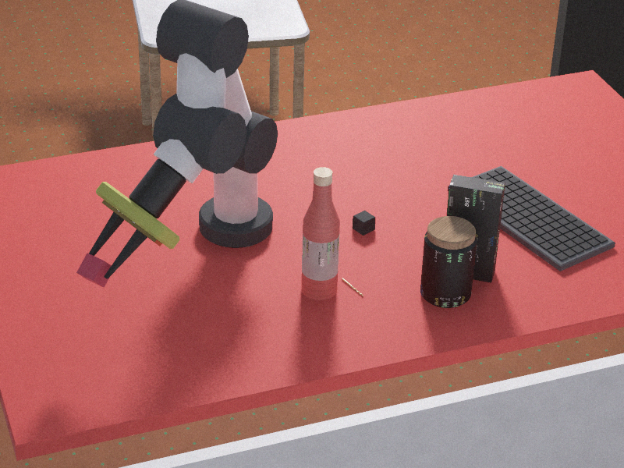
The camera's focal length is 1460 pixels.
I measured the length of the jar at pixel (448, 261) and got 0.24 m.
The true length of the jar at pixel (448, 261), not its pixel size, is 0.24 m.
